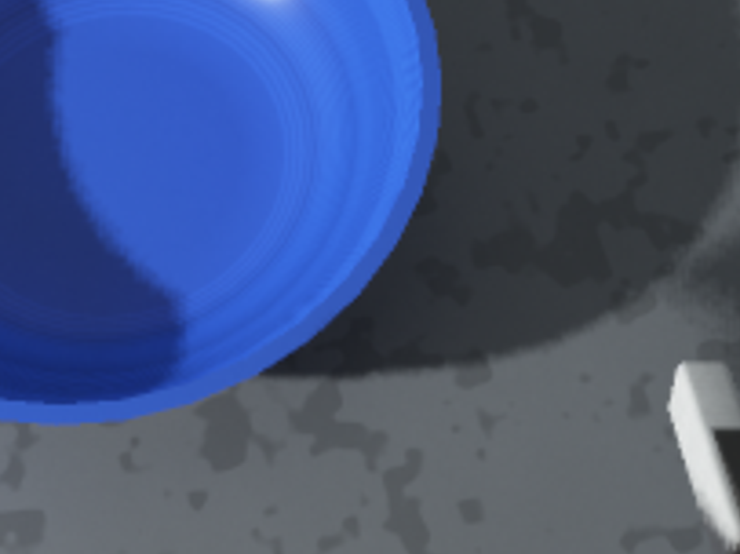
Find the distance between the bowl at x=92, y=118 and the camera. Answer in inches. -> around 9.9 inches
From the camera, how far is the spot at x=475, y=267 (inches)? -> around 9.6 inches
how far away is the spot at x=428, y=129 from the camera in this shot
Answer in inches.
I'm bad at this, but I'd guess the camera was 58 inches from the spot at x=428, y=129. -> around 8.7 inches
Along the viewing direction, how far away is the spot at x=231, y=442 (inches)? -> around 9.2 inches
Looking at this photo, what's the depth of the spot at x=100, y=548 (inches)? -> around 9 inches
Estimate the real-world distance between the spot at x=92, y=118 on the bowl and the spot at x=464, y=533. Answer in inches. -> around 3.7 inches
